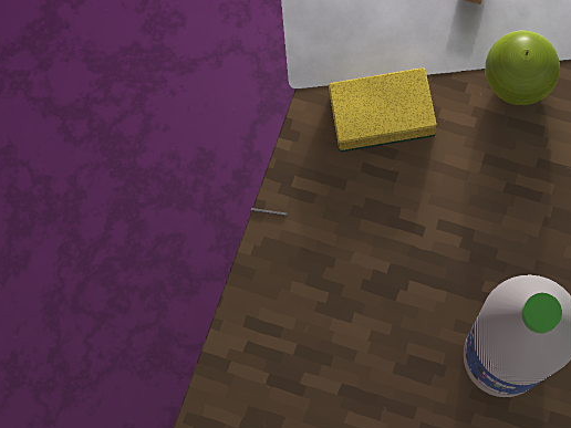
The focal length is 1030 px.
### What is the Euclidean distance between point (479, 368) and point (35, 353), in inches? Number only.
47.3

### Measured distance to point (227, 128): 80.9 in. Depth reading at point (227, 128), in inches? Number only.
80.9

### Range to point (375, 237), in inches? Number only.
45

